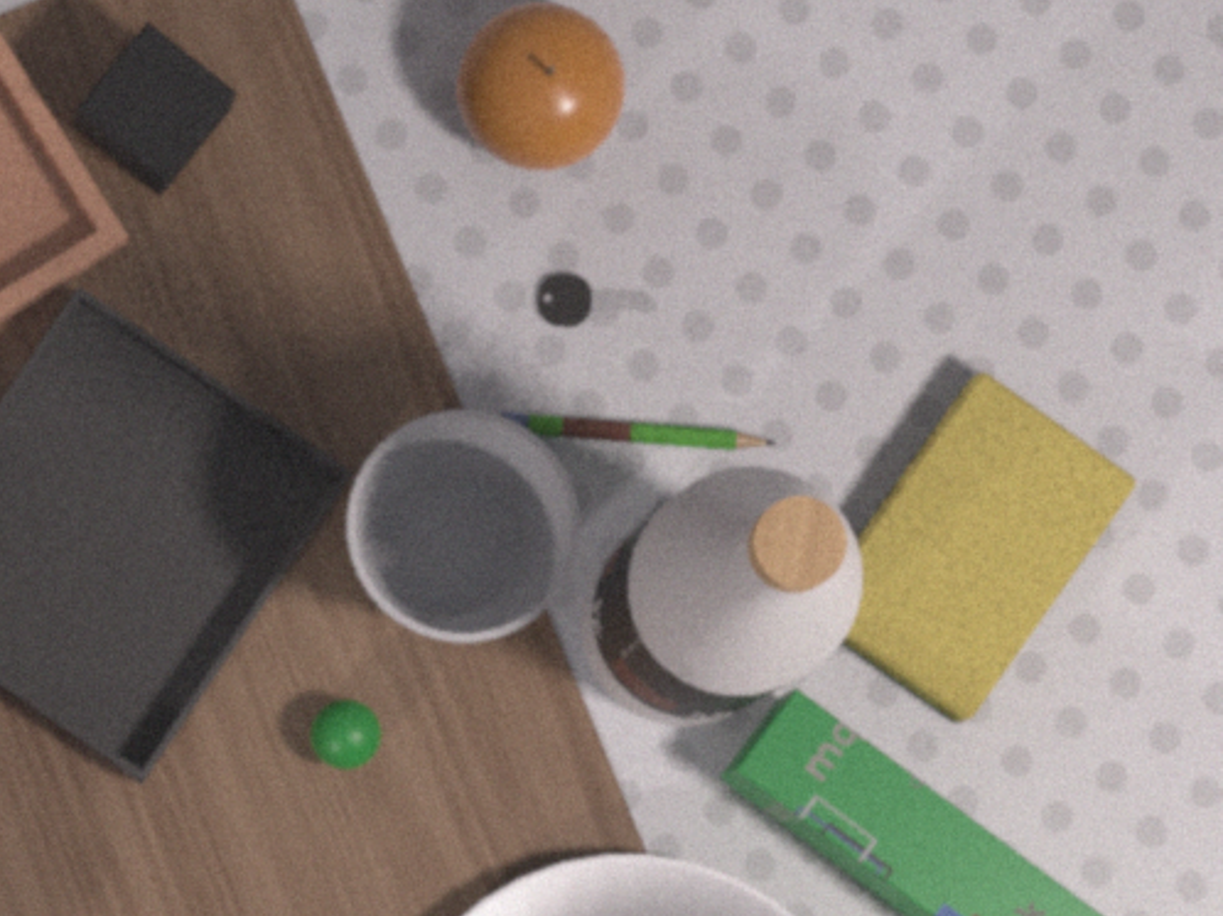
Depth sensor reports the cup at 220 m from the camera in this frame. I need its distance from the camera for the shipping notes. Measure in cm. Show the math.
220 m can't be right, so I'll go by the picture.
True size ≈ 8.4 cm
Edges: (347, 525), (578, 525)
Size in the image = 578 − 347 = 231 px
Focal length ≈ 6130 px
Depth = focal length × true size ÷ size in the image = 6130 × 8.4 ÷ 231 = 222.9 cm
